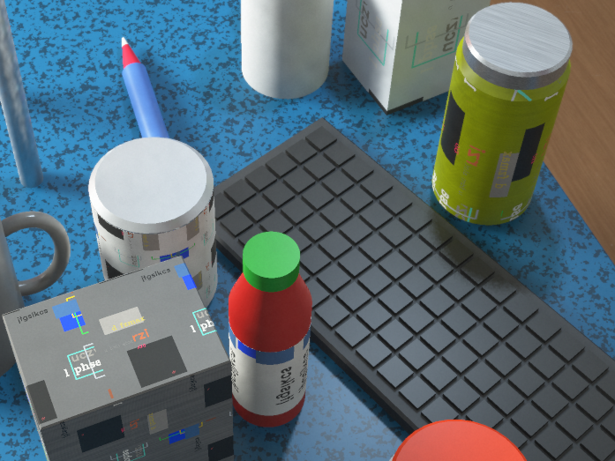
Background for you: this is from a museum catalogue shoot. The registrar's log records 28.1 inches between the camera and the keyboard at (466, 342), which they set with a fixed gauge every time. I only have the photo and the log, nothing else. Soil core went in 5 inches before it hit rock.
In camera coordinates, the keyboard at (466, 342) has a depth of 28.1 inches.
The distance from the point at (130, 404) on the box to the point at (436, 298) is 10.4 inches.
